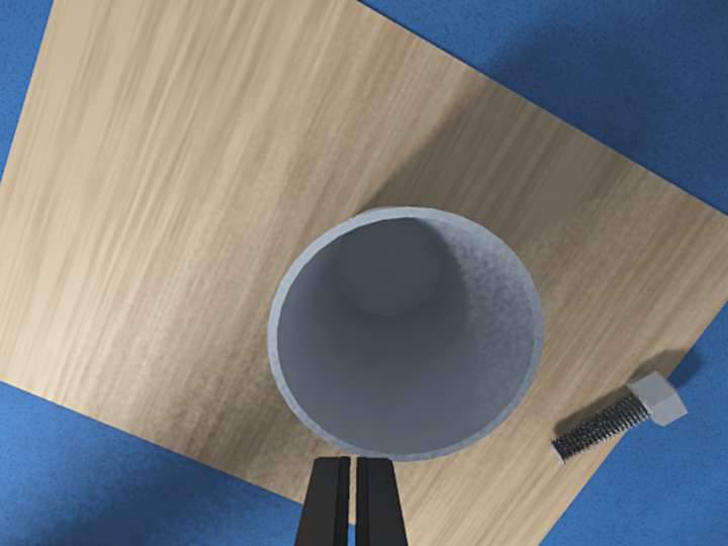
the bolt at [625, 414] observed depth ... 9.7 inches
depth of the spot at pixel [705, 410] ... 10.5 inches
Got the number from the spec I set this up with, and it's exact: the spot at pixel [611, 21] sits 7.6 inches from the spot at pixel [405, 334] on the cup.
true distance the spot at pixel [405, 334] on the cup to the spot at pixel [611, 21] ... 7.6 inches
